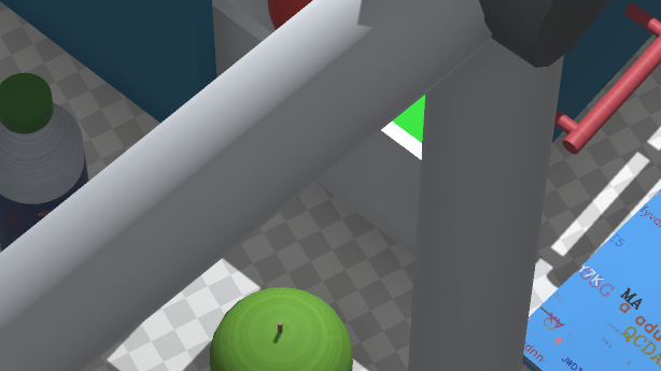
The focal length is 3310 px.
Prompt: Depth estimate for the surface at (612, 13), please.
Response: About 1.85 m

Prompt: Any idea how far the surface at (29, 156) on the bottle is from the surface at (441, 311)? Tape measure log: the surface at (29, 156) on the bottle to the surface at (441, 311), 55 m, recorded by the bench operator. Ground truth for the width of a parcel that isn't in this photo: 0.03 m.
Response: That 55 m doesn't fit this picture. I'd estimate 0.33 m.

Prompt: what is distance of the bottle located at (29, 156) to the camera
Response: About 1.77 m

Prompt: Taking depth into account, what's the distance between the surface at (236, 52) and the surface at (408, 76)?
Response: About 0.59 m

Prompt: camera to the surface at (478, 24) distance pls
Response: About 1.26 m

